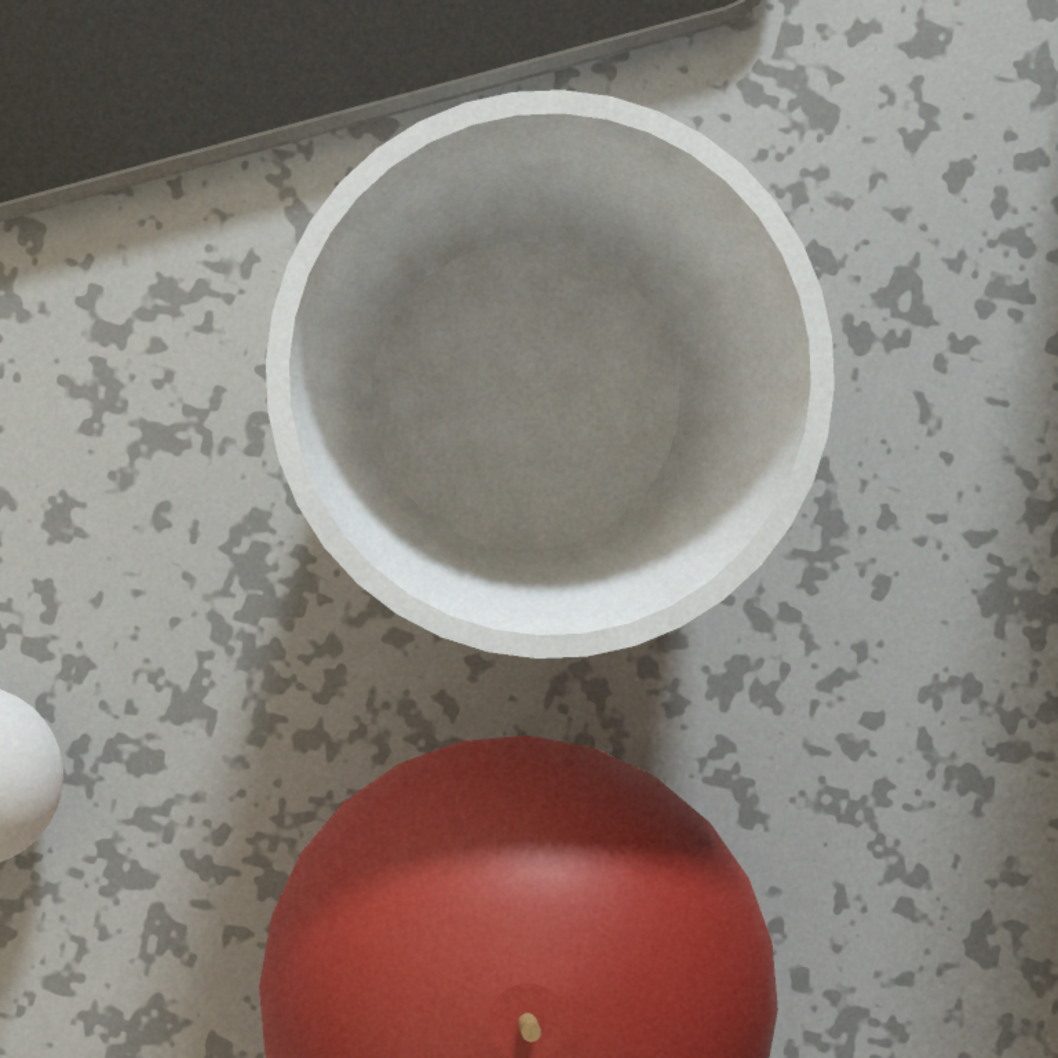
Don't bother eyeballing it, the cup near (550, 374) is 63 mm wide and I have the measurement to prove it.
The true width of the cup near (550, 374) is 63 mm.
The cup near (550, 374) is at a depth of 503 mm.
